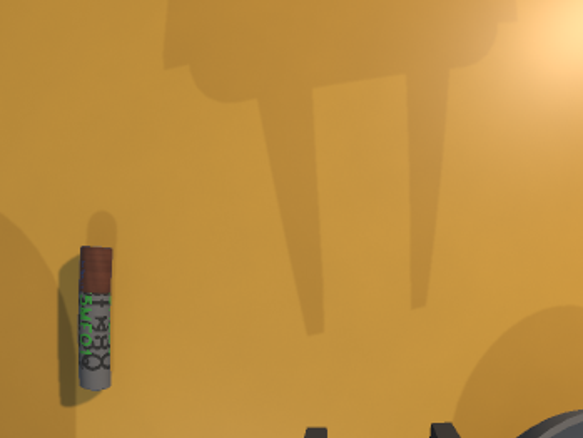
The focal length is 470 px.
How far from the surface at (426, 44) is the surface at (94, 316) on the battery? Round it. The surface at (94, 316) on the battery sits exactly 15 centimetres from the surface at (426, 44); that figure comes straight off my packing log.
Straight line: 15 centimetres.
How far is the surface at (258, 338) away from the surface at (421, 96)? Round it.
10 centimetres
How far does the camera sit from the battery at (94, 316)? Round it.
Depth: 14 centimetres.
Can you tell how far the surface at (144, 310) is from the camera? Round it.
That's 15 centimetres.
